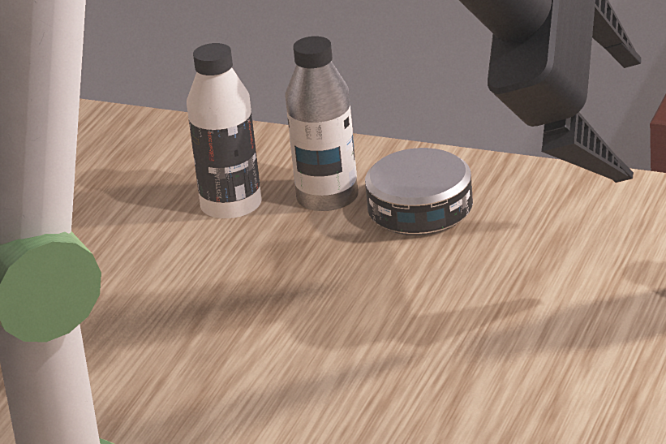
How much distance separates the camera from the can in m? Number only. 1.77
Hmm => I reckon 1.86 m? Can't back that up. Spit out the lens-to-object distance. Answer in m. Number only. 1.77
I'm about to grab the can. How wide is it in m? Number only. 0.08
